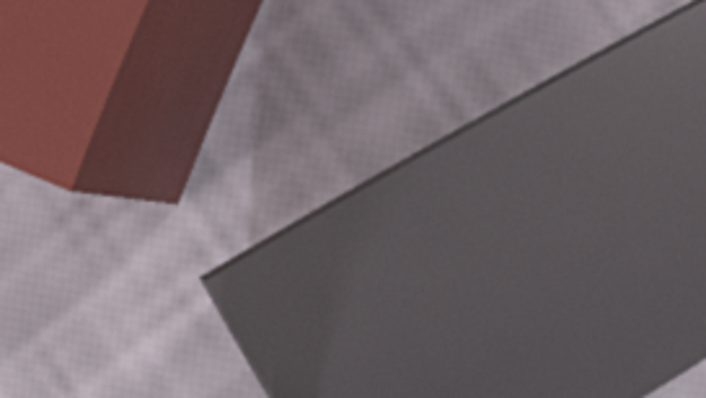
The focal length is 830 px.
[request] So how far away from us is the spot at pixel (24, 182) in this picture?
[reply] 0.165 meters from the camera.
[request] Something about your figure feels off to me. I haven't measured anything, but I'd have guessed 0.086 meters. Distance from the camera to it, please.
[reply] Its depth is about 0.165 meters.
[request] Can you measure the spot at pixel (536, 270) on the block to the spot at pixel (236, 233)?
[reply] It's about 0.069 meters.
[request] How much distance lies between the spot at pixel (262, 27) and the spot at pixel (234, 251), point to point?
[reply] 0.046 meters
